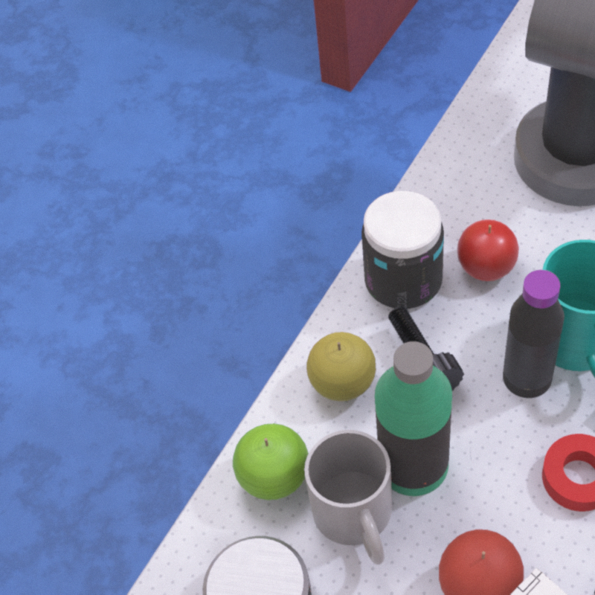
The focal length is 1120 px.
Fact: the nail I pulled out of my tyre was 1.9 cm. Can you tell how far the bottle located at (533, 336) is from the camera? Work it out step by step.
Real span: about 4.5 cm
Edges: (508, 330), (560, 337)
Span in the image = sqrt((560 - 508)^2 + (337 - 330)^2) = 52 px
Distance from the camera = focal length * real span / span in the image = 1120 * 4.5 / 52 = 96.9 cm
